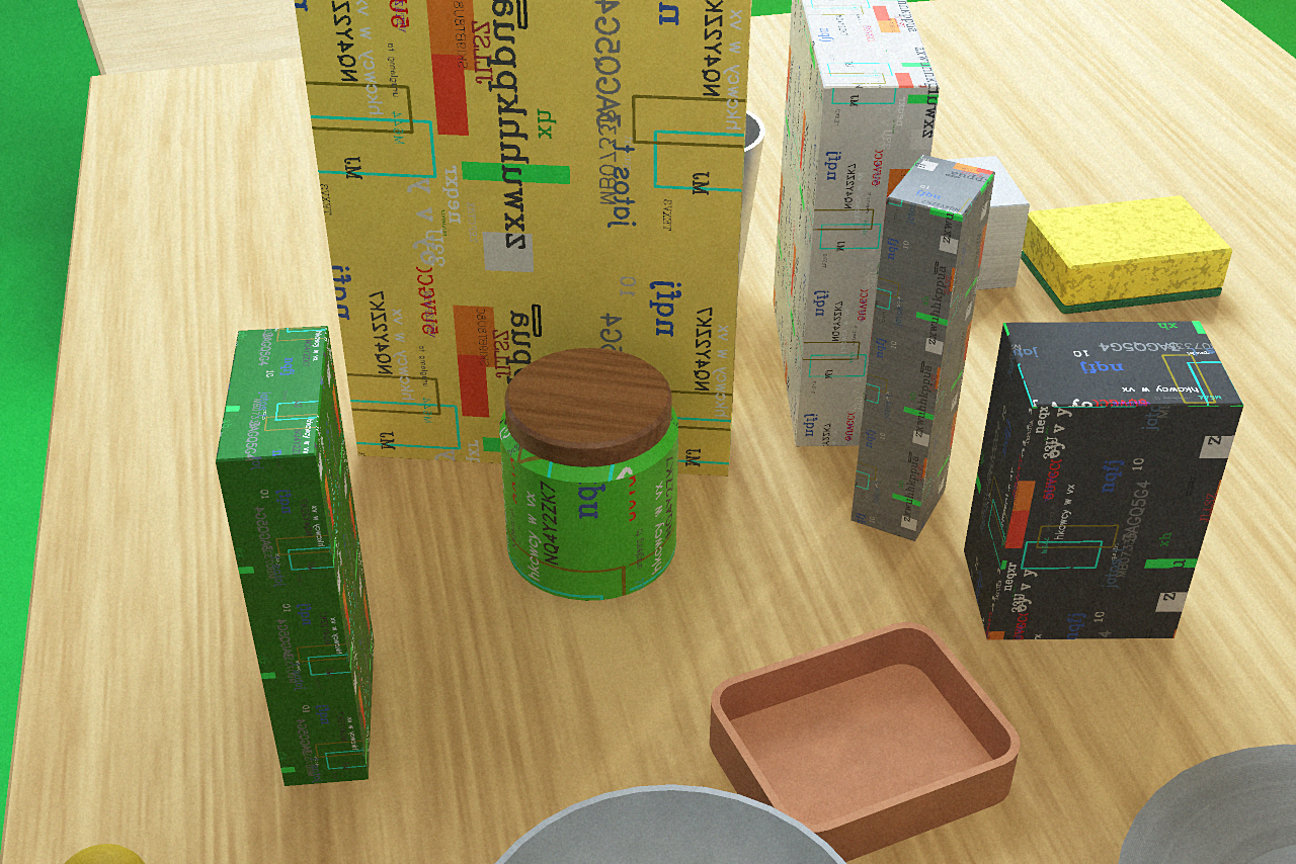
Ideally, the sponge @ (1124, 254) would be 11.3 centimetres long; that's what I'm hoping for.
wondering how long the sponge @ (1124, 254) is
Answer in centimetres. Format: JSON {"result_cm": 12.8}
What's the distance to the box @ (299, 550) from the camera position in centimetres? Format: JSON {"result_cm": 62.7}
